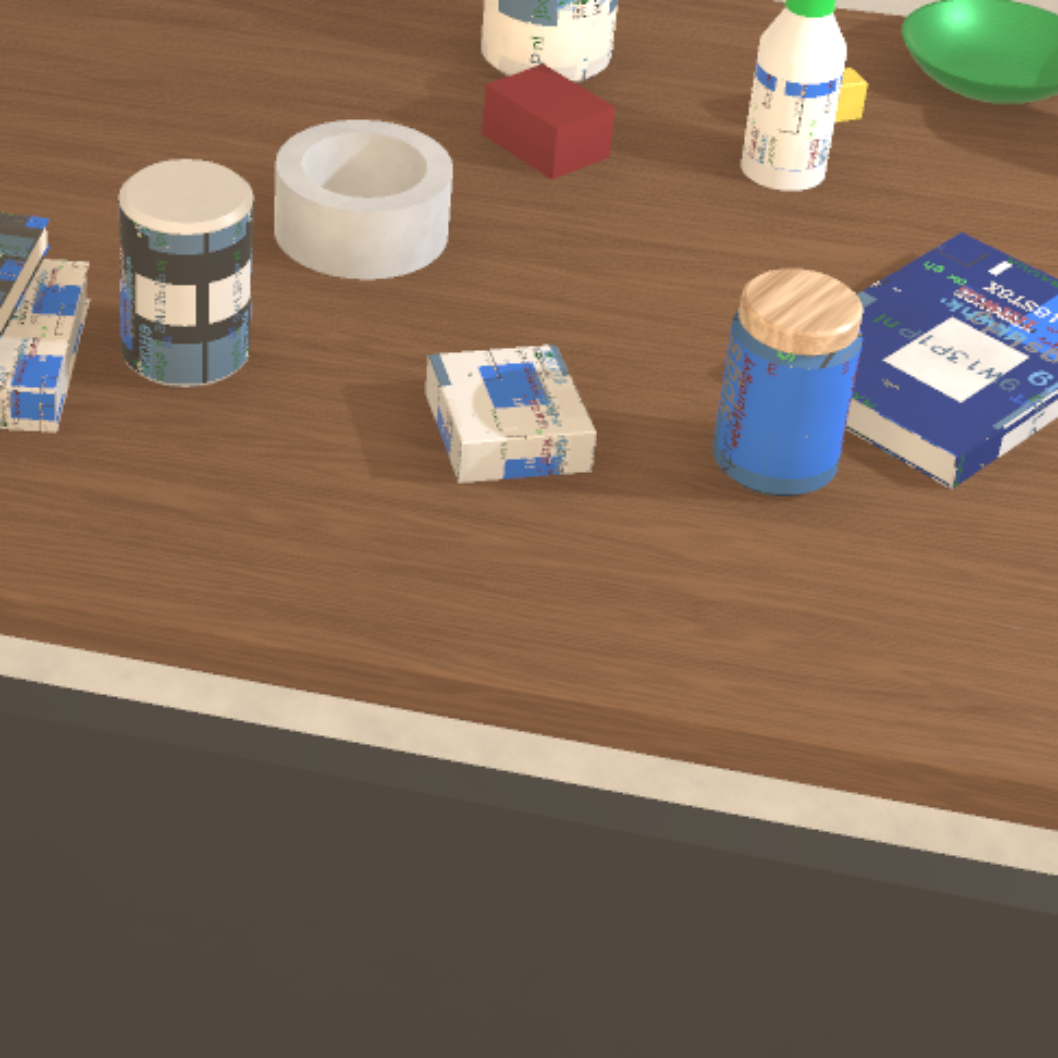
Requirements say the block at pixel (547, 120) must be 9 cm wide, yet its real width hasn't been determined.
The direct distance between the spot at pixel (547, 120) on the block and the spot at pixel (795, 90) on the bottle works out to 15 cm.
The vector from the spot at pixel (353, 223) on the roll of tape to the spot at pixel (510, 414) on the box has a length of 19 cm.
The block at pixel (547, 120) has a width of 6 cm.
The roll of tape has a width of 10 cm.
